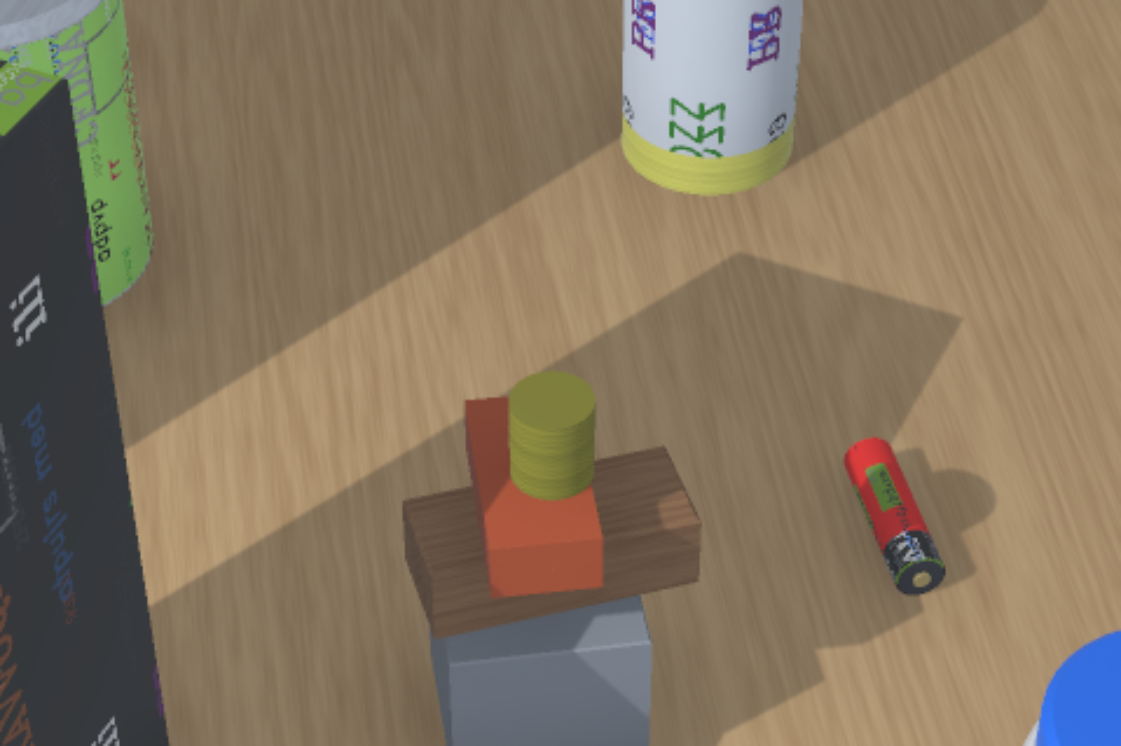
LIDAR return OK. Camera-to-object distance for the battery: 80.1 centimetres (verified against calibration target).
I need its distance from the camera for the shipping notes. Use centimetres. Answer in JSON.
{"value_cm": 80.1}
